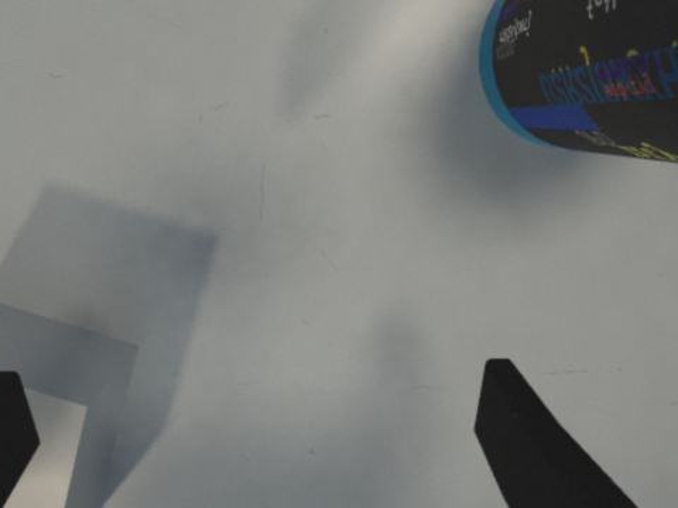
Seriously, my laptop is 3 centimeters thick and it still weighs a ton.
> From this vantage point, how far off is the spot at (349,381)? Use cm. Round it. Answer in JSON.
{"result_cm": 20}
